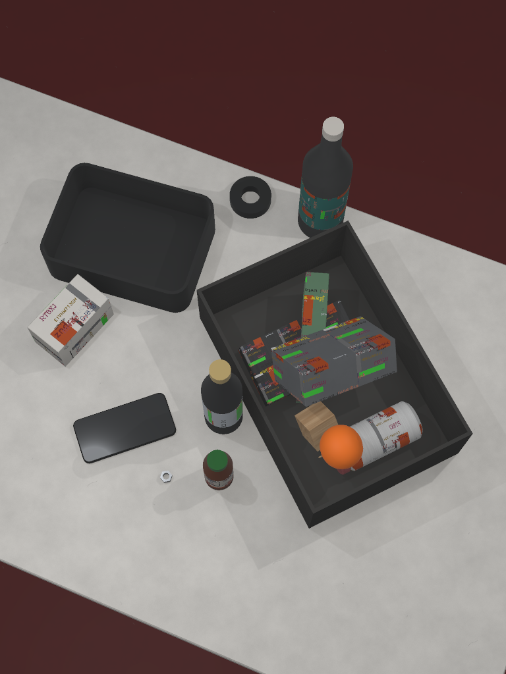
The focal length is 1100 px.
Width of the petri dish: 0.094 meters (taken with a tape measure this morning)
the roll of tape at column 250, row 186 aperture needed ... 0.07 meters.
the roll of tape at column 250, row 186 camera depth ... 1.84 meters.
